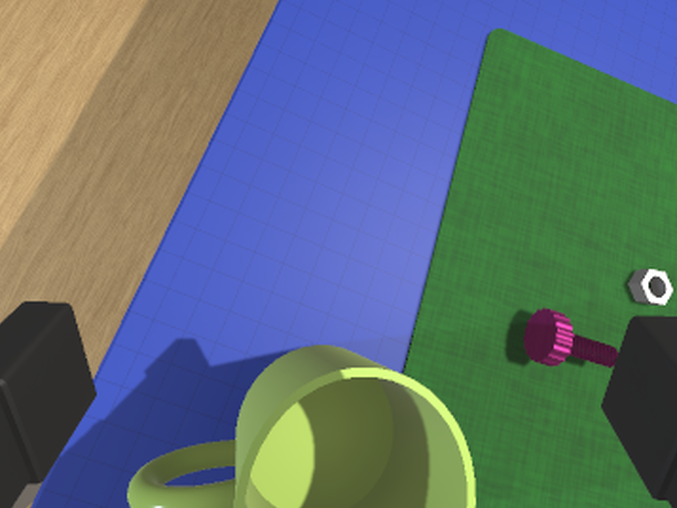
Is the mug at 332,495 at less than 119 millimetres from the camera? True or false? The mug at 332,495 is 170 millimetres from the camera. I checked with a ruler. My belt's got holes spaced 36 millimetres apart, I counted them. False.
